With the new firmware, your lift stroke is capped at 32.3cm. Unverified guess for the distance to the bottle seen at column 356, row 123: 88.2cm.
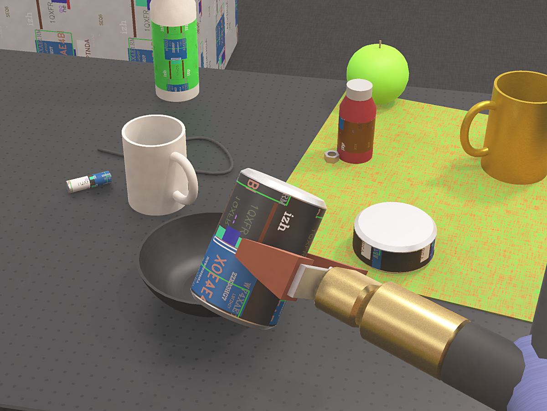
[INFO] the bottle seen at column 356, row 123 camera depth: 106.4cm
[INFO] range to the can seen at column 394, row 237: 92.1cm
